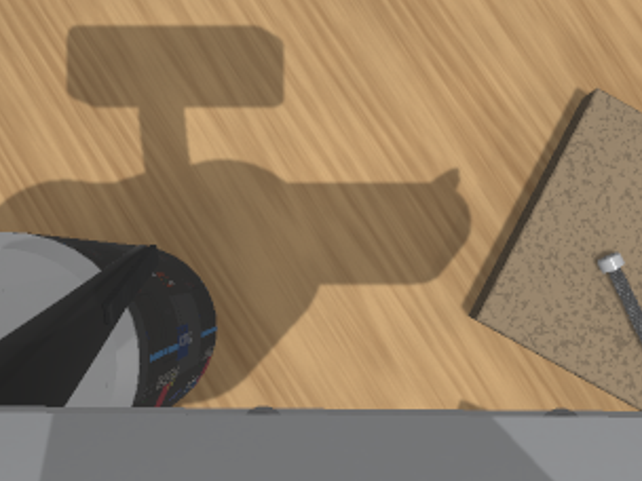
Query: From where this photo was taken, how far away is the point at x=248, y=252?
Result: Around 12.4 inches.
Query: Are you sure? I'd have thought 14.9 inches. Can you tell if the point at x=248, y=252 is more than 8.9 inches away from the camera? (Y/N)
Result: Y.
